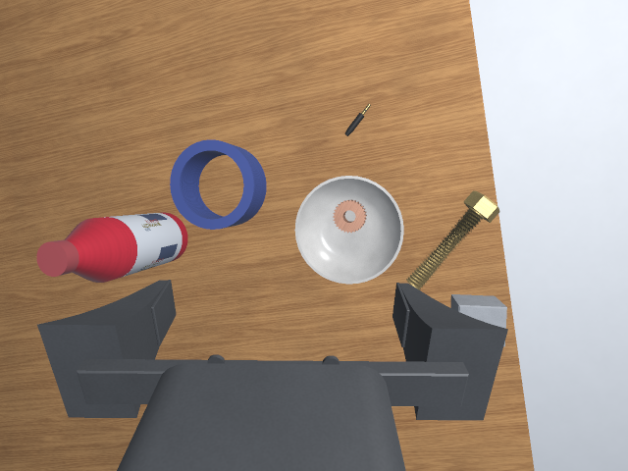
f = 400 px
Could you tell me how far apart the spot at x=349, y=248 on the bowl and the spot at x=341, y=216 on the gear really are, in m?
approximately 0.047 meters

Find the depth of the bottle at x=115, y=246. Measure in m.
approximately 0.374 meters

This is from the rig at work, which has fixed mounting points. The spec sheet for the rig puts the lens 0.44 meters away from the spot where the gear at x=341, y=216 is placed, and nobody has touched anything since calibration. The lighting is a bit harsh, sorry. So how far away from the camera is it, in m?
0.44 meters

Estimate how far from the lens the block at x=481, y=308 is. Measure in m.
approximately 0.406 meters

